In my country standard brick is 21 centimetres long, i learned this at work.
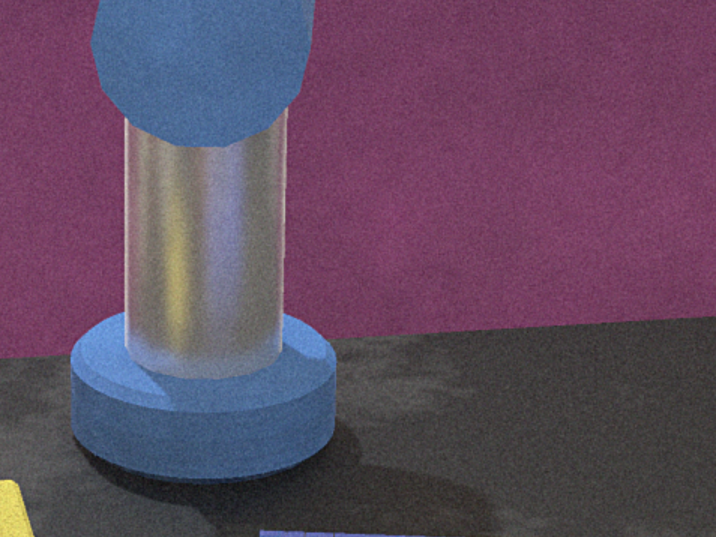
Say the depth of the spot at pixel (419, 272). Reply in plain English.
The z-distance from the camera to the spot at pixel (419, 272) is 148.3 centimetres.
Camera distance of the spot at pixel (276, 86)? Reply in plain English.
Along the camera's viewing axis, the spot at pixel (276, 86) is 110.9 centimetres out.
